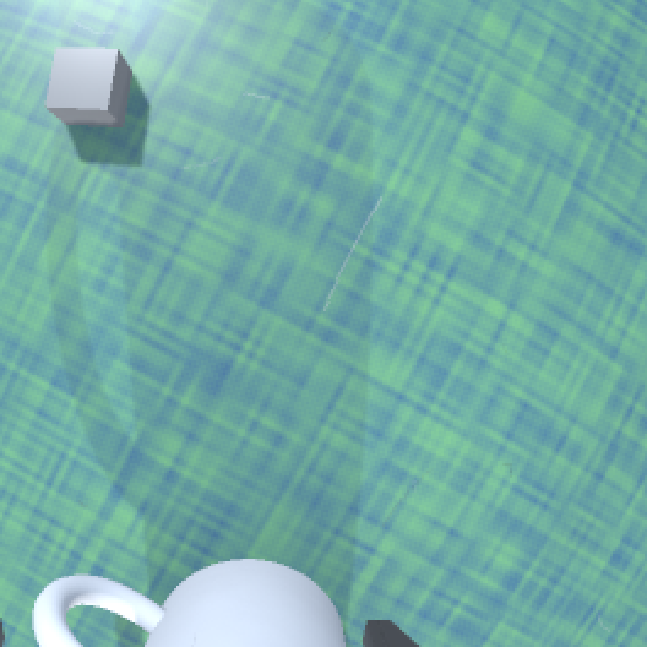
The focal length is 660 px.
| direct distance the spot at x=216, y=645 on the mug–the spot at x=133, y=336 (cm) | 10.8 |
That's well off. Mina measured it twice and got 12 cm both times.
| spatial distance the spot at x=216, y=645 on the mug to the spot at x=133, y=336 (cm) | 12 |
